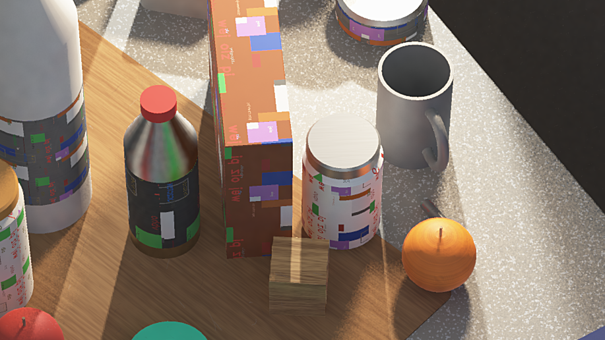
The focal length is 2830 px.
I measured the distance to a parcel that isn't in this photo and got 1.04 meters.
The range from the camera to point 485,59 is 2.93 meters.
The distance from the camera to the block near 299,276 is 2.37 meters.
